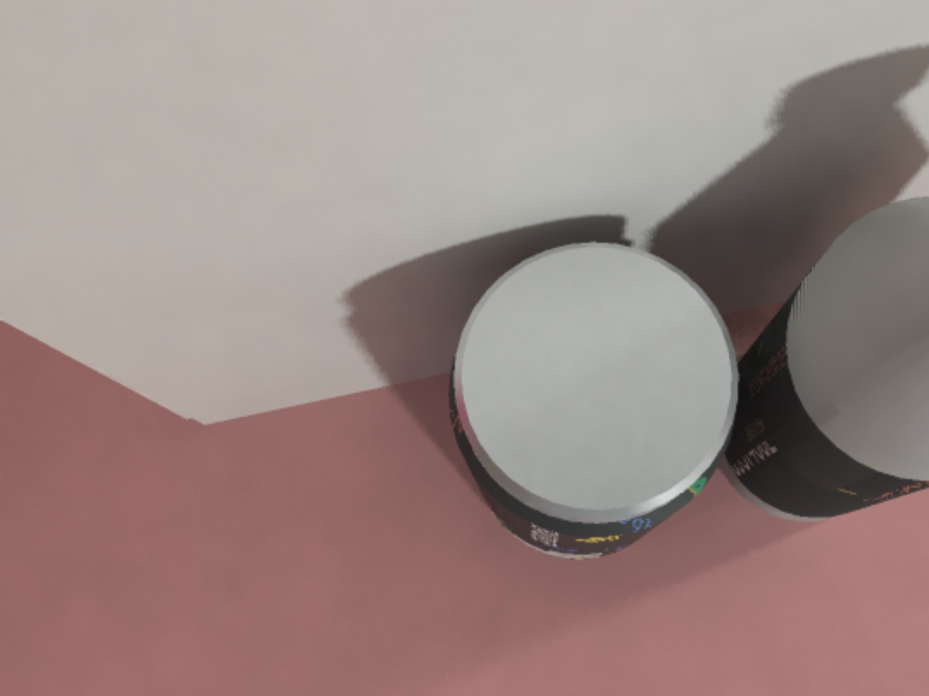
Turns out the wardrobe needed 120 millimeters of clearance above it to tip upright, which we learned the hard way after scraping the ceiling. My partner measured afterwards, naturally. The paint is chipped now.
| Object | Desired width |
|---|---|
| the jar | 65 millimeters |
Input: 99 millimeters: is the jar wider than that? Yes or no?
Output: no
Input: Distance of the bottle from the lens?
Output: 206 millimeters
